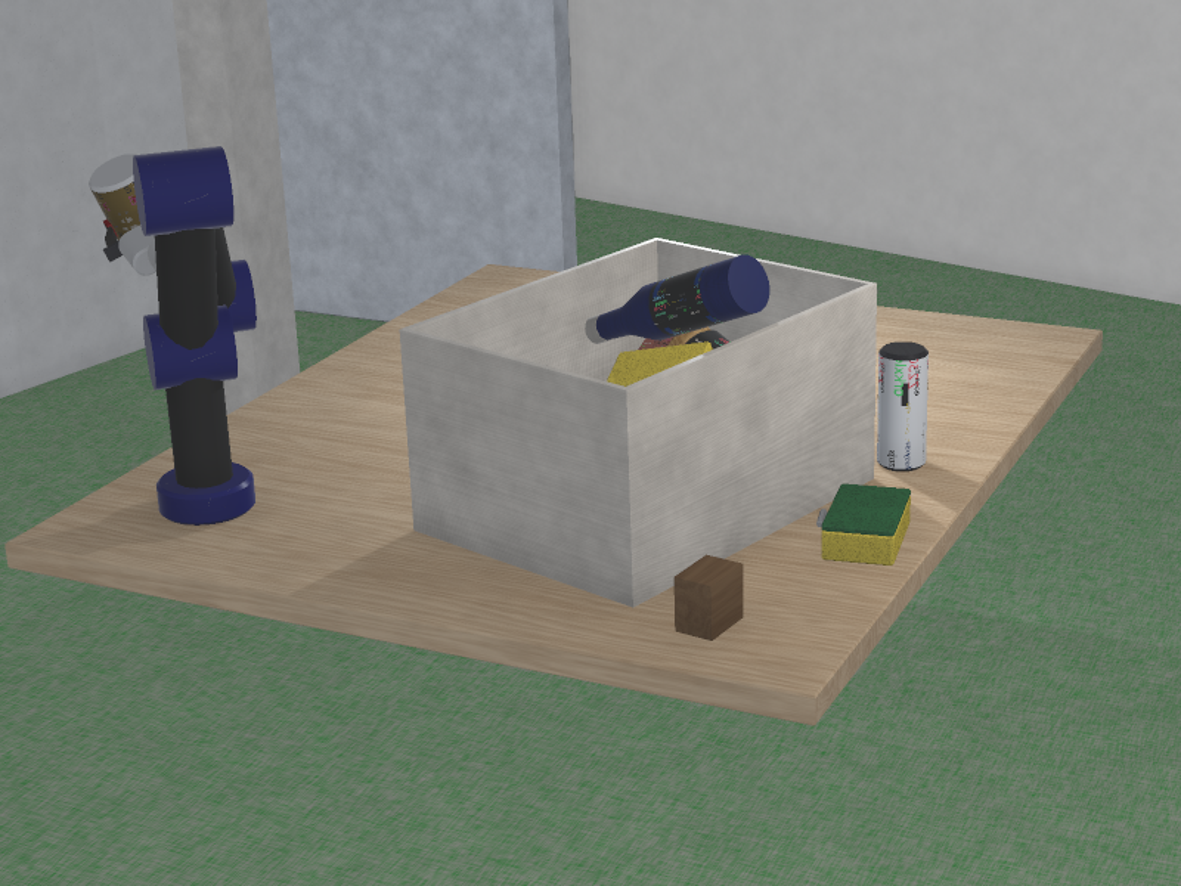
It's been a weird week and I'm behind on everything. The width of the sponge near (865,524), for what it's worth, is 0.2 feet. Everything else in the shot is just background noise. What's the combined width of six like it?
1.2 feet.

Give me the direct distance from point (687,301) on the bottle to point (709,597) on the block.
0.9 feet.

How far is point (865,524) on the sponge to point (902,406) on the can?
0.6 feet.

